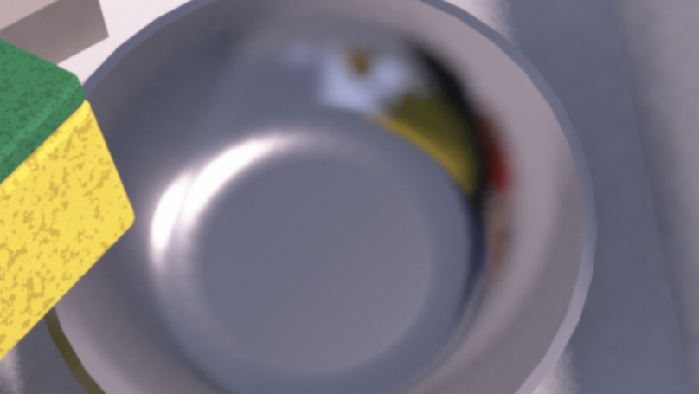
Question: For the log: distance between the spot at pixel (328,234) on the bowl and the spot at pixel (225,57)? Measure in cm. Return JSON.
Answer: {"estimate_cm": 5.1}

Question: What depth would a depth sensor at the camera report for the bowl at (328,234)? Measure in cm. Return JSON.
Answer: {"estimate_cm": 45.2}

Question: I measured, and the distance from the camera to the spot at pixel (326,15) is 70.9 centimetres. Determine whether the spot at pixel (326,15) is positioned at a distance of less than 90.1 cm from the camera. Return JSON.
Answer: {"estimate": true}

